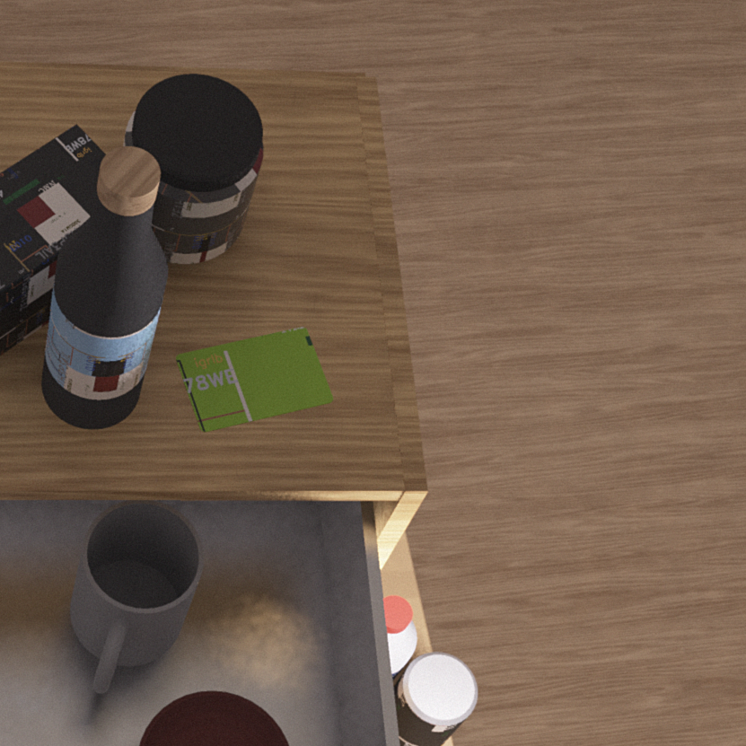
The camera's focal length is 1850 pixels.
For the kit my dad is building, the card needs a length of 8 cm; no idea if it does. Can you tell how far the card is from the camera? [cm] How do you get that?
Real span ≈ 8.5 cm
Endpoints: (188, 394), (319, 363)
Span in the image = sqrt((319 - 188)^2 + (394 - 363)^2) = 135 px
Distance from the camera = focal length * real span / span in the image = 1850 * 8.5 / 135 = 116.5 cm
